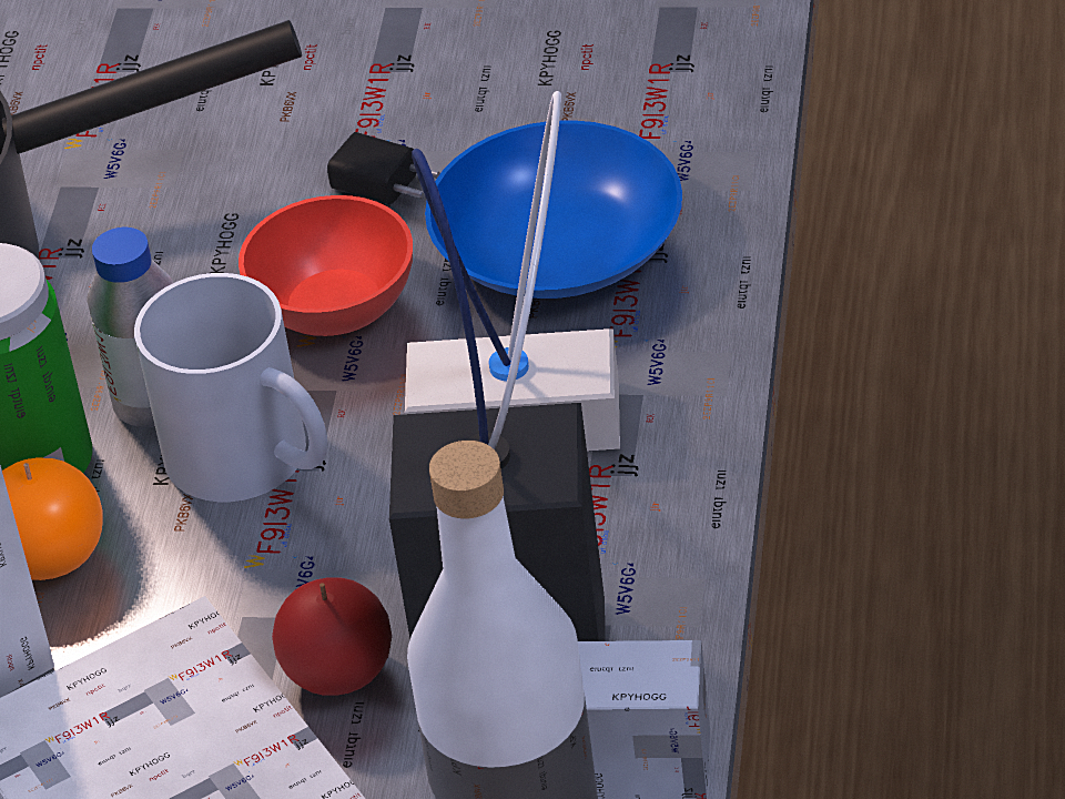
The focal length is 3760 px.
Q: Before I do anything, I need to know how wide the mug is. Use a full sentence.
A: The span of the mug from edge to edge is 0.08 m.
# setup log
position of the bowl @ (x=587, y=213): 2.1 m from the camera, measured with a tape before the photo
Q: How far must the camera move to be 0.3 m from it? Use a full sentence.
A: Going by the figure you gave, it's 1.8 m.
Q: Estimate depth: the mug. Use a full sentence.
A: The mug has a depth from the camera of 1.92 m.
